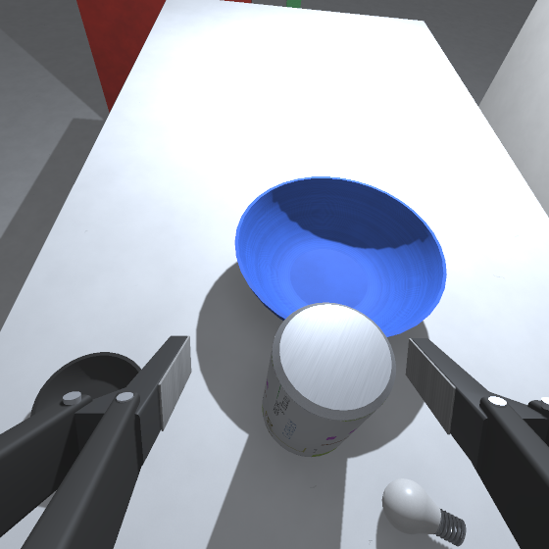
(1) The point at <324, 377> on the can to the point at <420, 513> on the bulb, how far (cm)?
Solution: 12.2 cm
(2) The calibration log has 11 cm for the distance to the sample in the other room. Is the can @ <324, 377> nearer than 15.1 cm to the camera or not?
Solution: no
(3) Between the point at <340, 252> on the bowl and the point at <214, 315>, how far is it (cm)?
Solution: 15.5 cm
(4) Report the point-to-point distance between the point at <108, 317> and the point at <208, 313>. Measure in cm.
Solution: 9.1 cm
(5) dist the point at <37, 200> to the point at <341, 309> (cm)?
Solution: 147 cm
